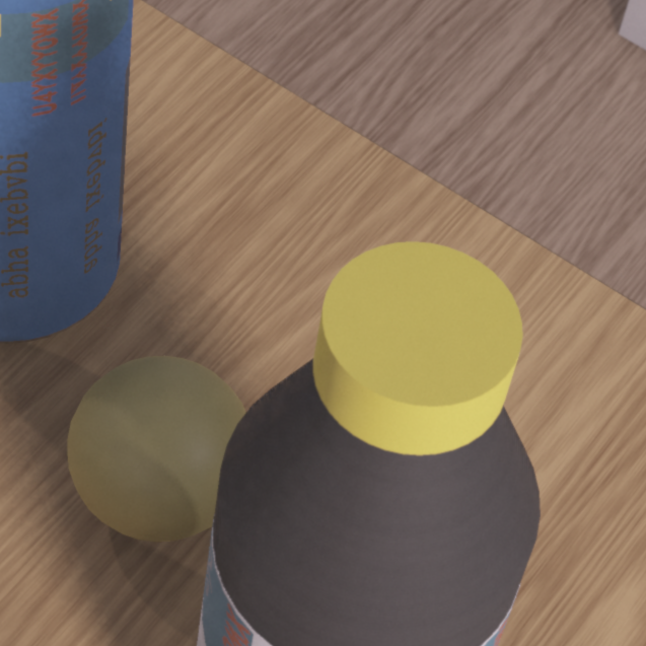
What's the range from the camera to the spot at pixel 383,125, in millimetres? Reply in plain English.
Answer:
The camera depth at the spot at pixel 383,125 is 1575 mm.
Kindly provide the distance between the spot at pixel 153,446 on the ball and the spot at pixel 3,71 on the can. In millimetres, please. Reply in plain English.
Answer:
In the real scene, the spot at pixel 153,446 on the ball and the spot at pixel 3,71 on the can are separated by 82 mm, point to point.
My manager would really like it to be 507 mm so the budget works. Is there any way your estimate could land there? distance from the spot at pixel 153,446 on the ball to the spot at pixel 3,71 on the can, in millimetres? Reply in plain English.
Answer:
In the real scene, the spot at pixel 153,446 on the ball and the spot at pixel 3,71 on the can are separated by 82 mm, point to point.
